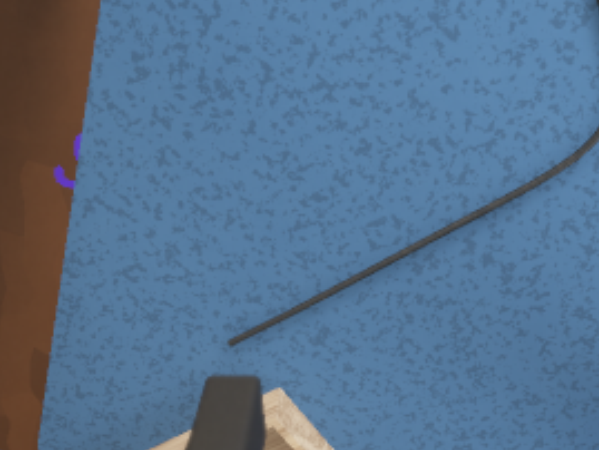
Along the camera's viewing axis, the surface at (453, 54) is 30.4 cm out.
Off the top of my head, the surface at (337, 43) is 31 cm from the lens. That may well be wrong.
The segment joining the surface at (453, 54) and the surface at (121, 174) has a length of 14.9 cm.
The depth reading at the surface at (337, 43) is 30.6 cm.
